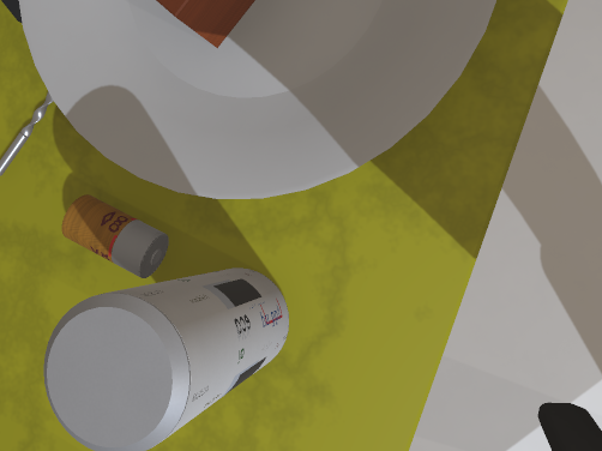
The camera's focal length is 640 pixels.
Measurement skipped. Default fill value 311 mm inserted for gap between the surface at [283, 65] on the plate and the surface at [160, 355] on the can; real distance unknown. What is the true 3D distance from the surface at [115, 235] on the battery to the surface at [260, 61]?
116 mm.

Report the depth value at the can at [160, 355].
202 mm.

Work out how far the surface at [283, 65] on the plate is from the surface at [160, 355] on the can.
179 mm.

